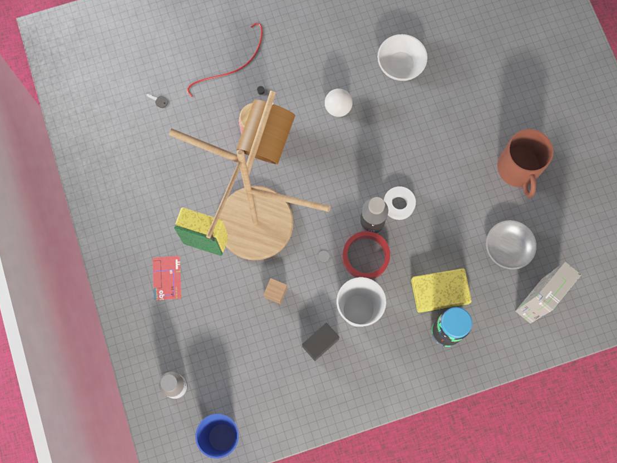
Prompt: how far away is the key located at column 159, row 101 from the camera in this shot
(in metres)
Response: Approx. 1.85m.

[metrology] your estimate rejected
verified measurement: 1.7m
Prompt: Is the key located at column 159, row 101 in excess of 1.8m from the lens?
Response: No.

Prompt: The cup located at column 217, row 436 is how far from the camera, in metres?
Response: Approx. 1.55m.

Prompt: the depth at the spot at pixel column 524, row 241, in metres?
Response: Approx. 1.63m.

